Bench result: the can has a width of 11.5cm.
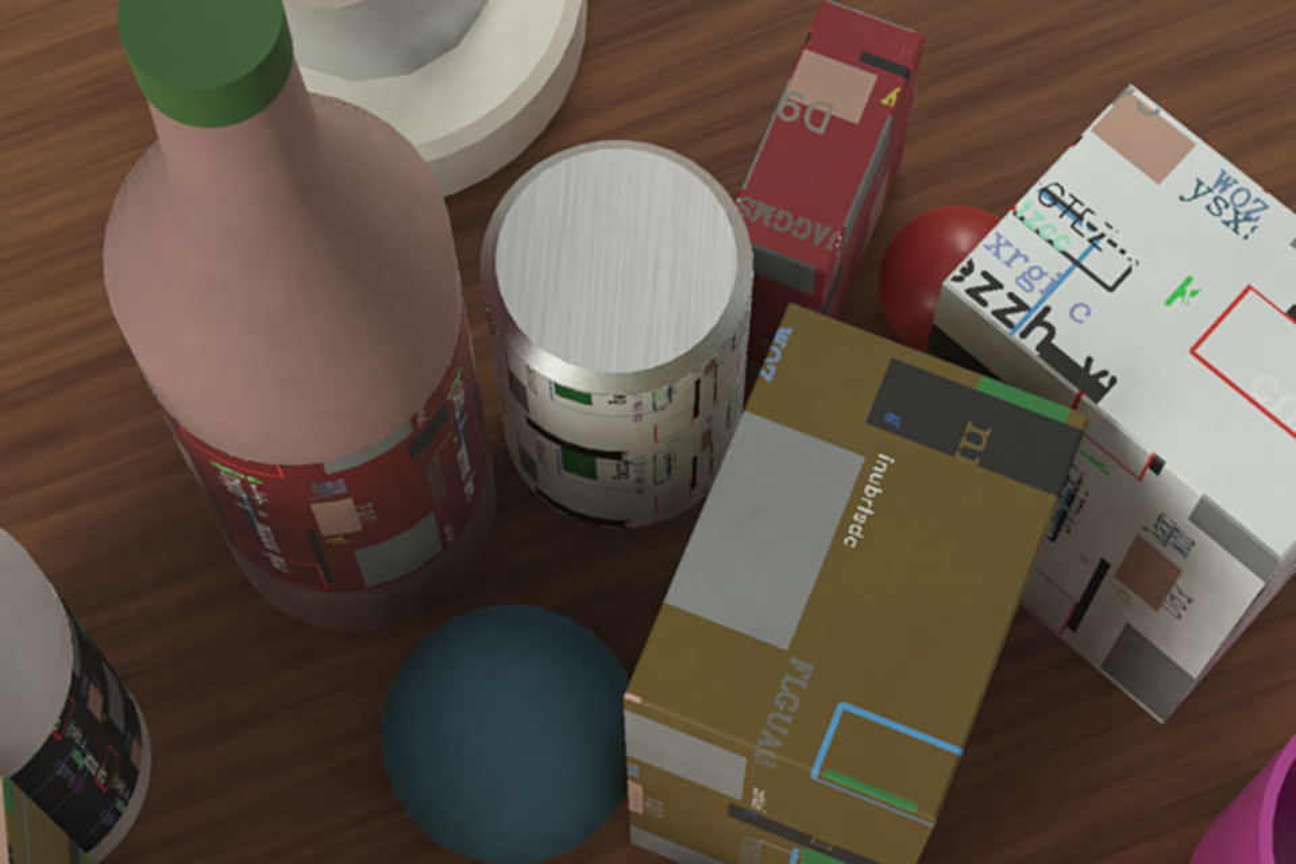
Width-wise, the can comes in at 11.5cm.
